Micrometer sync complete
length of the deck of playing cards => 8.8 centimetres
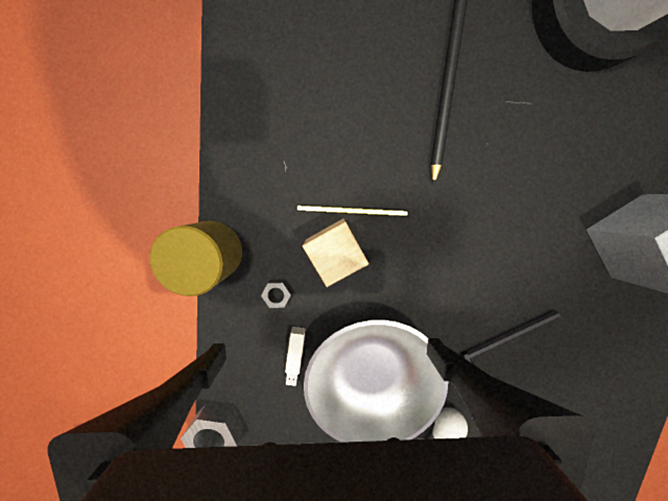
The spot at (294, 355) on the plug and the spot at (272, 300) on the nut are 4.6 centimetres apart.
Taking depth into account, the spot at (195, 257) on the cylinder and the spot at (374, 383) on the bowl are 16.9 centimetres apart.
